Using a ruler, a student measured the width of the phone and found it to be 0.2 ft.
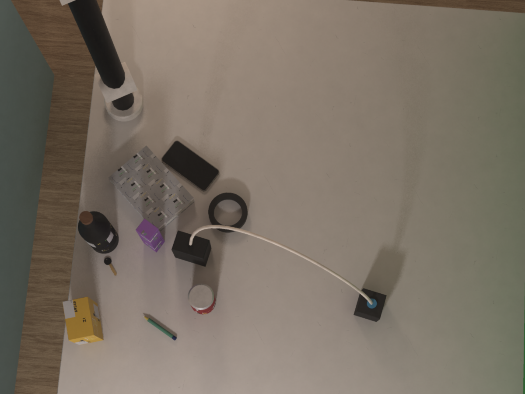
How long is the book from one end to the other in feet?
0.6 ft.
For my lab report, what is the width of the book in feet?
0.4 ft.
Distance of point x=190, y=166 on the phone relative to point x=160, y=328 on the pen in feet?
1.2 ft.
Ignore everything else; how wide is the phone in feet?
0.2 ft.
